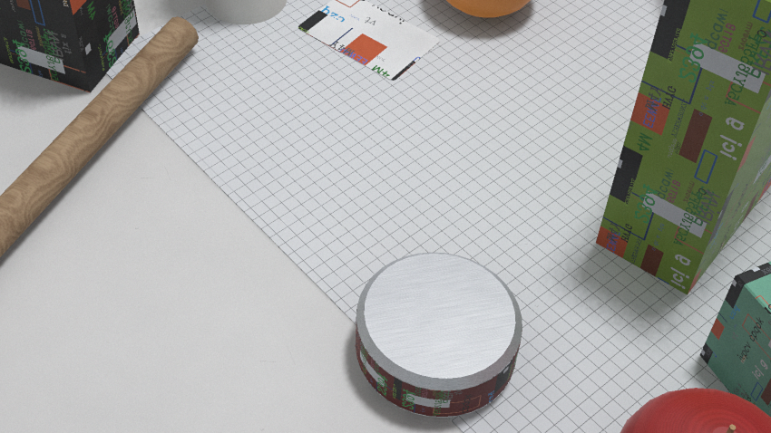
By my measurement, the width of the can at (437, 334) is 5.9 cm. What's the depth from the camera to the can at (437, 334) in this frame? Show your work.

Real span = 5.9 cm (your figure)
Edges: (356, 329), (520, 340)
Span in pixels = √((520 - 356)² + (340 - 329)²) = 164 px
Focal length ≈ 1100 px
Depth = focal length × real span / span in pixels = 1100 × 5.9 / 164 = 39.6 cm
